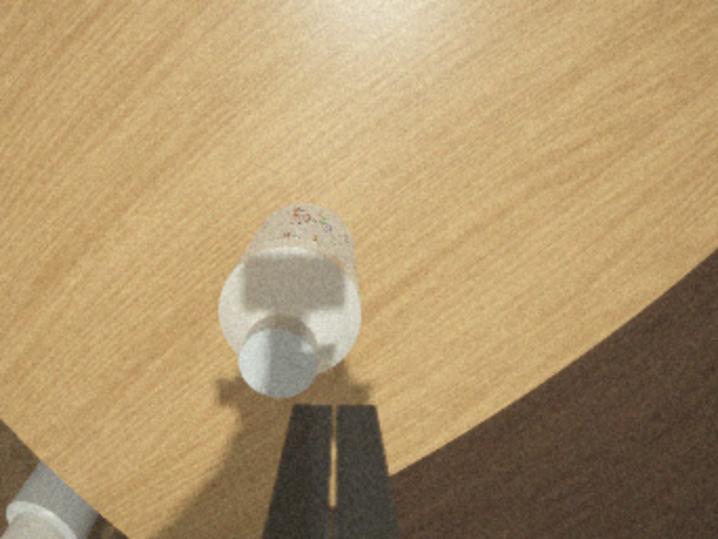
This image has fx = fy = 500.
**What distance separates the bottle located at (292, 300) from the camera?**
The depth is 0.201 m.

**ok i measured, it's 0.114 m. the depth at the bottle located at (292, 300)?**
According to the information above, 0.114 m.

